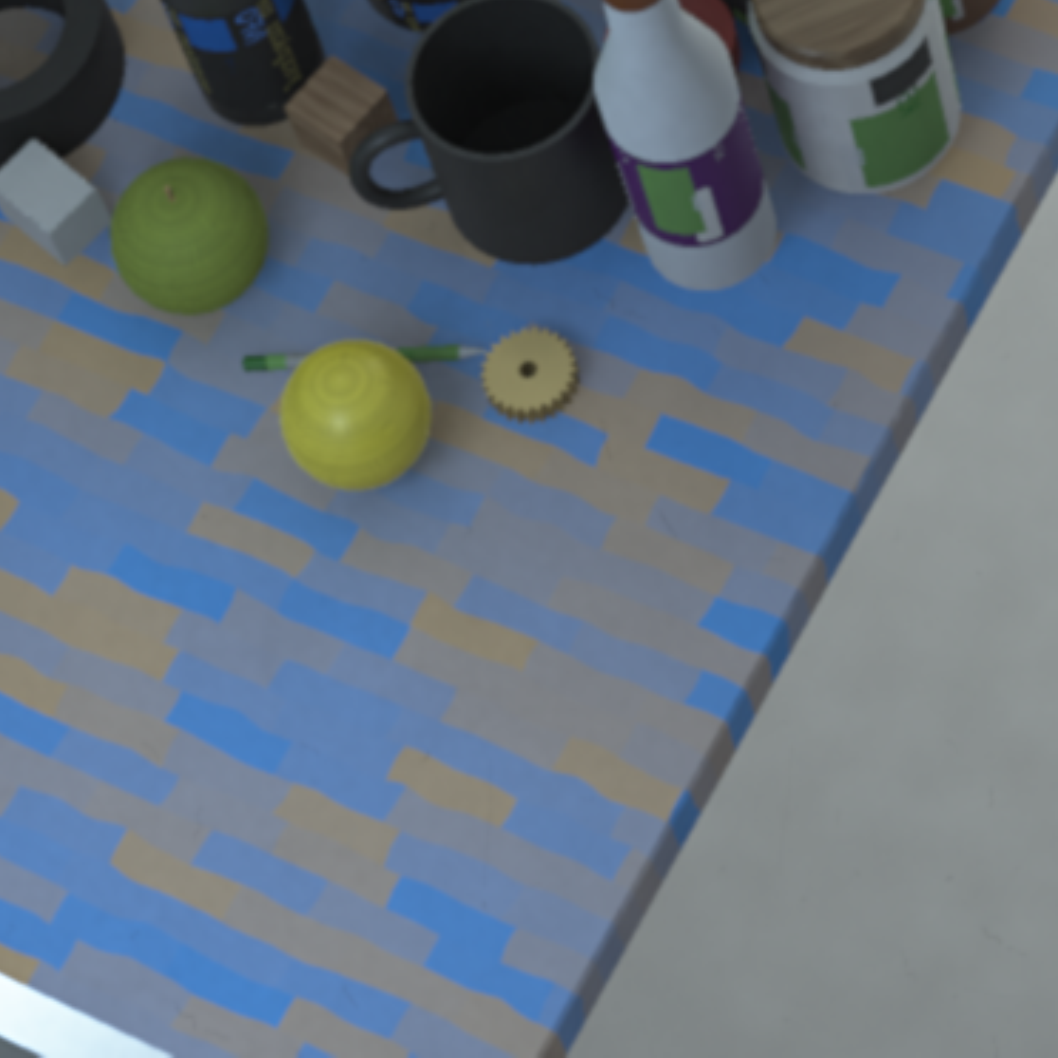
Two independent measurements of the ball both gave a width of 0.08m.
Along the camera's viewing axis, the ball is 2.99m out.
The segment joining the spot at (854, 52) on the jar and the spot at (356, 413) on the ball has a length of 0.32m.
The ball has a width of 0.08m.
